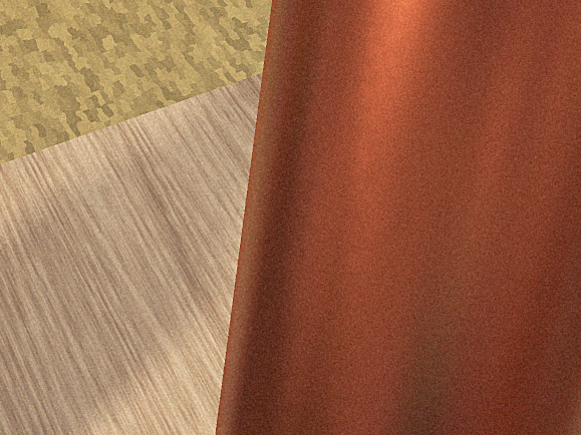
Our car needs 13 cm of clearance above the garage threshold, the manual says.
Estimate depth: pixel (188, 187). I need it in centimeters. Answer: Approximately 64.8 cm.
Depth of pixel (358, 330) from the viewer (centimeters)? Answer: Maybe 19.4 cm.
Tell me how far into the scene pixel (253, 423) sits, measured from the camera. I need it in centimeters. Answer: About 21.5 cm.
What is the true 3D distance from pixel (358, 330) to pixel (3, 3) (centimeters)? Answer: approx 215.8 cm
